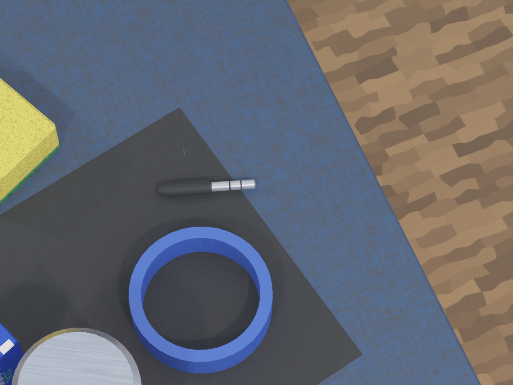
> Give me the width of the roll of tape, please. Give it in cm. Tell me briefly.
Probably around 9.1 cm.
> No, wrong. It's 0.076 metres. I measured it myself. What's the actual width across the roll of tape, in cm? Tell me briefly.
7.6 cm wide.
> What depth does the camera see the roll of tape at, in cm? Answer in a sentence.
It's 89.8 cm away.
